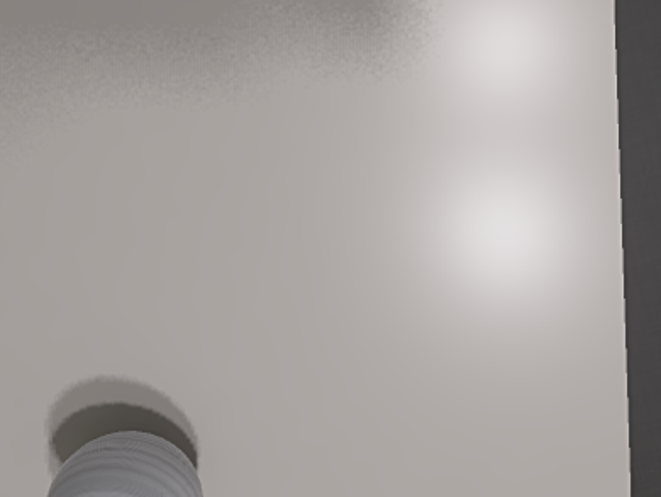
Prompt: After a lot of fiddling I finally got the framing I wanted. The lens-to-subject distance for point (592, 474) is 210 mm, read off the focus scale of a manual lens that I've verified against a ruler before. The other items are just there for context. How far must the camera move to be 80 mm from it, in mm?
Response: Going by the figure you gave, it's 130 mm.

